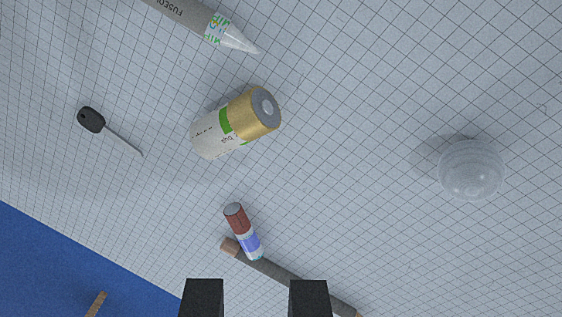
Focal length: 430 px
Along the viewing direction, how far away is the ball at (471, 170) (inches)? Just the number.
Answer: 8.1
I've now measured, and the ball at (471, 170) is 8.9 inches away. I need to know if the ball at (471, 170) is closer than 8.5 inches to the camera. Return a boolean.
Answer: false
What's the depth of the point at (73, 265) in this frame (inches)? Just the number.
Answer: 87.8
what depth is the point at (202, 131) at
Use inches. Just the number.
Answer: 10.5
